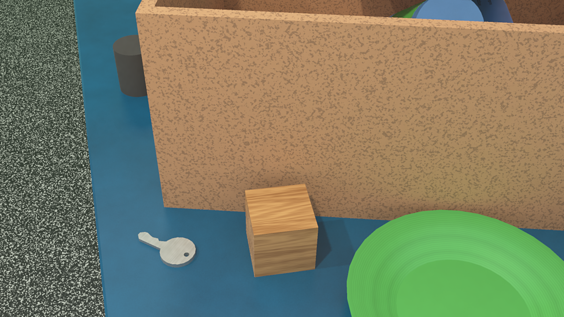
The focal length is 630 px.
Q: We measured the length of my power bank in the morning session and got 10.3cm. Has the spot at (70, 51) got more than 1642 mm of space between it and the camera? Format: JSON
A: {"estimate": true}
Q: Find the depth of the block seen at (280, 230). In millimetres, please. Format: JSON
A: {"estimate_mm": 423}
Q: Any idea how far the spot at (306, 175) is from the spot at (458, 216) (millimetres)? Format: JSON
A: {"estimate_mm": 118}
